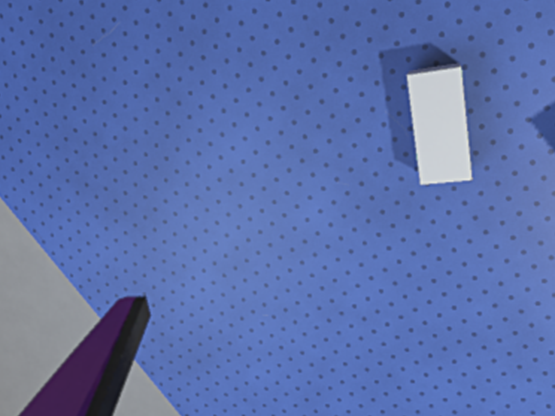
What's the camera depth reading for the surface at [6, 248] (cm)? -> 127.5 centimetres
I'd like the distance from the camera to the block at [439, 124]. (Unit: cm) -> 24.9 centimetres
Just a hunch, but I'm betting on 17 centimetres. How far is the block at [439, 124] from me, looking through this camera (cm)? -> 24.9 centimetres
